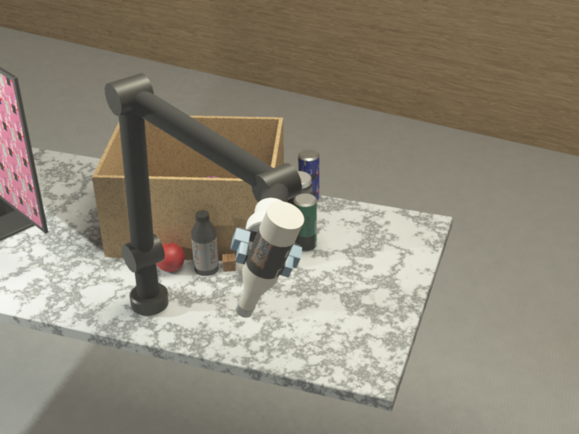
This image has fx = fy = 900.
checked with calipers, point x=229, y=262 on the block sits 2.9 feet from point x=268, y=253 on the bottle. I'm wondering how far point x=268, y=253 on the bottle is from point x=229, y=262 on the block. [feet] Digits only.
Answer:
2.9
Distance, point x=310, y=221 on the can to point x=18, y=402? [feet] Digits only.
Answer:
6.7
